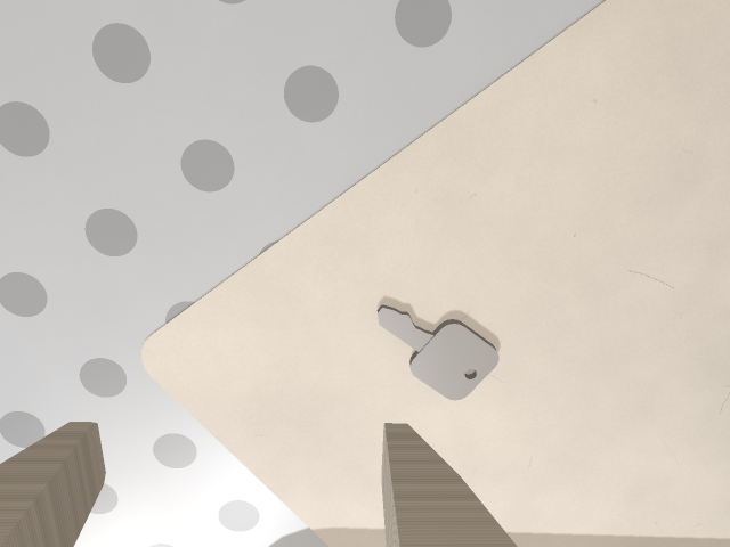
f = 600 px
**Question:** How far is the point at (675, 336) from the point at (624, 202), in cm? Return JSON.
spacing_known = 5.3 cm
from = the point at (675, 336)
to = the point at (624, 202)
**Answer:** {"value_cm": 5.3}

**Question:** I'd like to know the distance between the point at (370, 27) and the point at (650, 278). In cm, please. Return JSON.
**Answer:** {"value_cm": 11.7}

